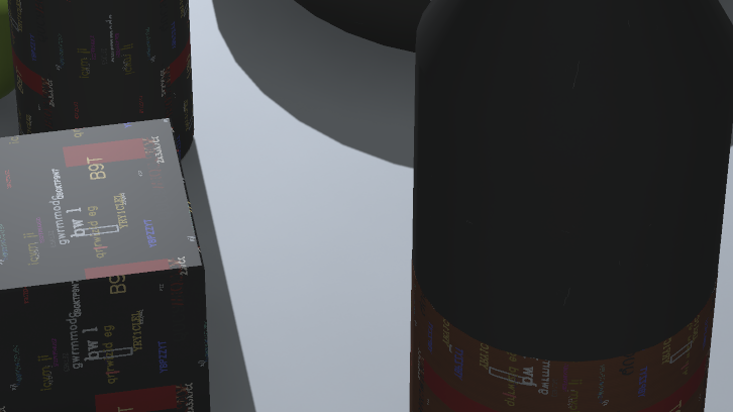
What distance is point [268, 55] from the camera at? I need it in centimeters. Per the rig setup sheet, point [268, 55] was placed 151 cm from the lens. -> 151
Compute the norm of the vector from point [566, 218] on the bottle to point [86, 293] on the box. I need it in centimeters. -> 27.8
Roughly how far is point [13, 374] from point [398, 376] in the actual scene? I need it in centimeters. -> 17.4
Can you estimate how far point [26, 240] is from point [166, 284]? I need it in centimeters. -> 6
